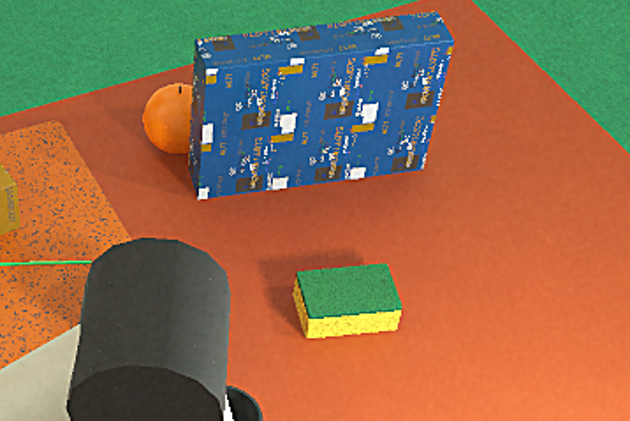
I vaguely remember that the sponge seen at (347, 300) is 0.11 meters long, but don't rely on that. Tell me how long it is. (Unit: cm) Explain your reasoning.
Distance ≈ 131.2 cm
Endpoints: (297, 305), (396, 295)
Size in pixels = √((396 - 297)² + (305 - 295)²) = 100 px
Focal length ≈ 1270 px
Actual size = distance × size in pixels / focal length = 131.2 × 100 / 1270 = 10.3 cm
